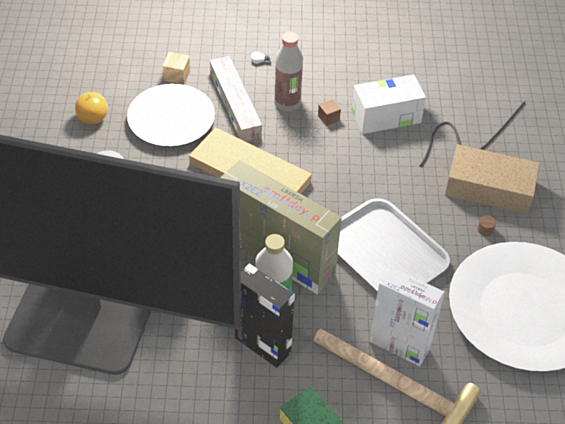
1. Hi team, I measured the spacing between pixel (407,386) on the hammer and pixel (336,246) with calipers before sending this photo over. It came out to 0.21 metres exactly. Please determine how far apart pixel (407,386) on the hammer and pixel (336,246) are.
0.21 metres
